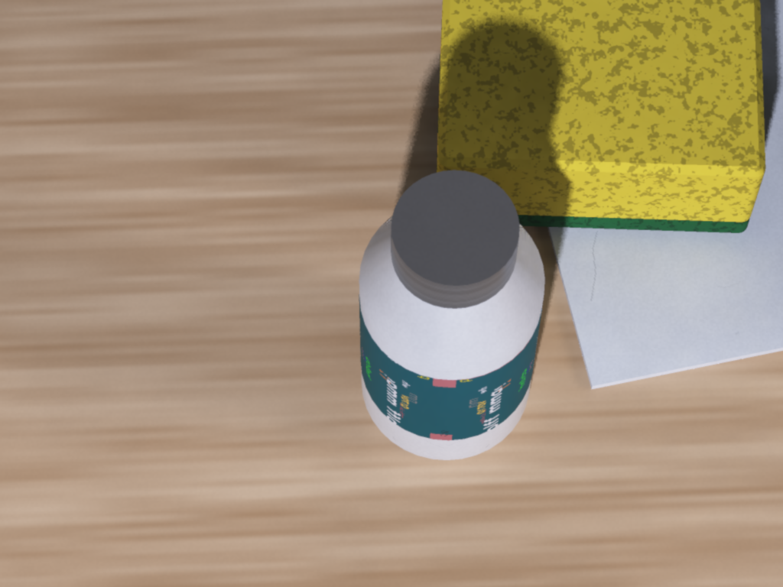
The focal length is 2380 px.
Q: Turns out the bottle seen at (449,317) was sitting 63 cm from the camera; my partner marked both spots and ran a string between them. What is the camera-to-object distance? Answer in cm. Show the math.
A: Distance ≈ 63.0 cm (your figure)
So the depth is 63.0 cm.
